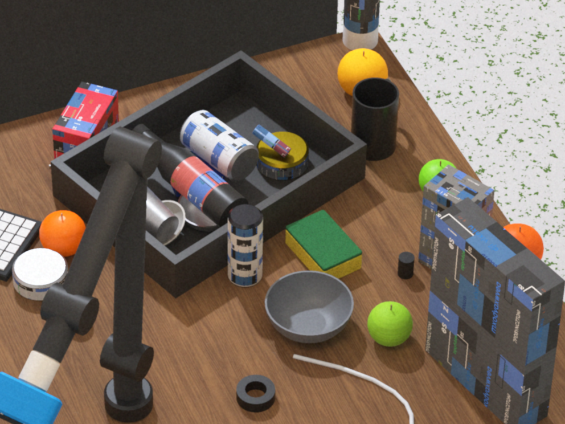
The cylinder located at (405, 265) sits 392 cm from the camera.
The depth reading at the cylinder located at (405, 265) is 392 cm.
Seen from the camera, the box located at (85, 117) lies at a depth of 408 cm.
